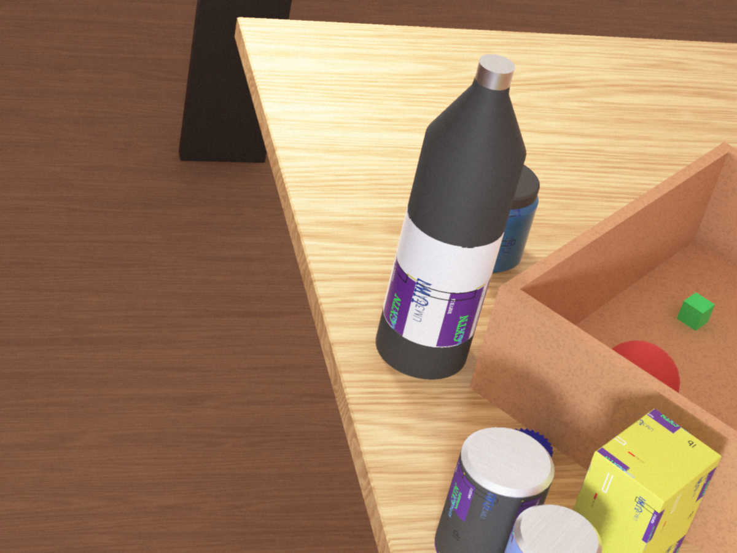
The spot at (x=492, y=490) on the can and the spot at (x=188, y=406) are 1.58 meters apart.
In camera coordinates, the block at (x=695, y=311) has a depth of 1.51 meters.
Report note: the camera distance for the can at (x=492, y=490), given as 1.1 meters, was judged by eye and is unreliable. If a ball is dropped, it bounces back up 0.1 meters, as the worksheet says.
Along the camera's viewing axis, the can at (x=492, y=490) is 1.15 meters out.
